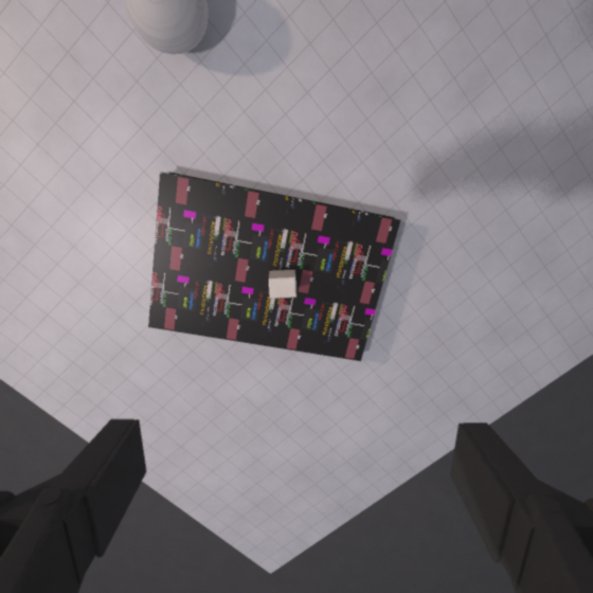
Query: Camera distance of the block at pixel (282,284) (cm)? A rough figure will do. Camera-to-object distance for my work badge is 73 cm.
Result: 37
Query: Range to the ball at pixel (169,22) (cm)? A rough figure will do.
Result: 30
